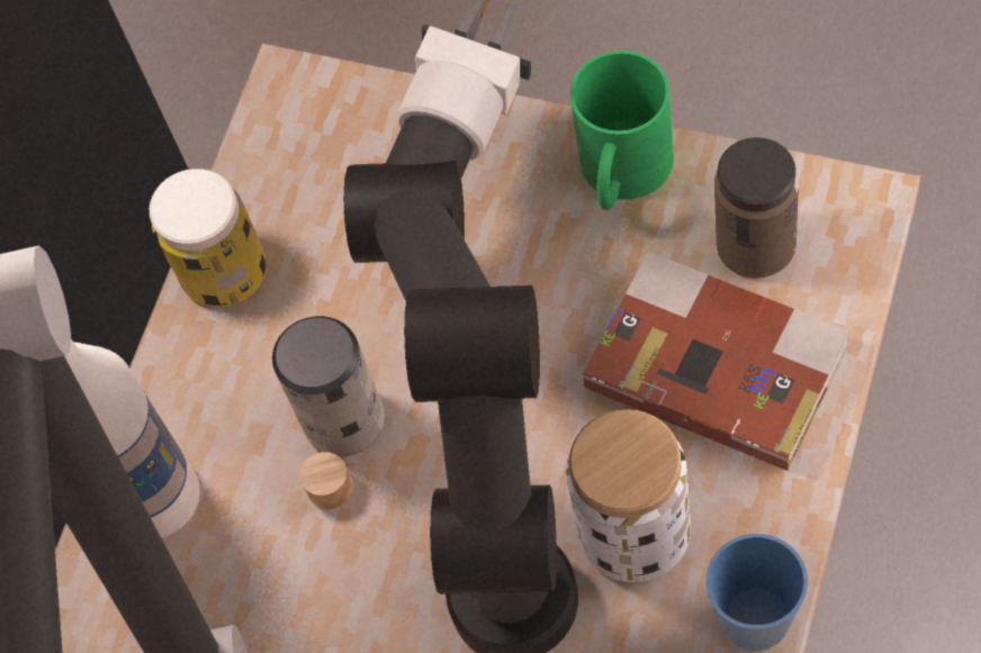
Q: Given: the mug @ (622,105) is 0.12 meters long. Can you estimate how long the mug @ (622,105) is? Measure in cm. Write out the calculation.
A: True size = 12.0 cm (your figure)
Answer: 12.0 cm
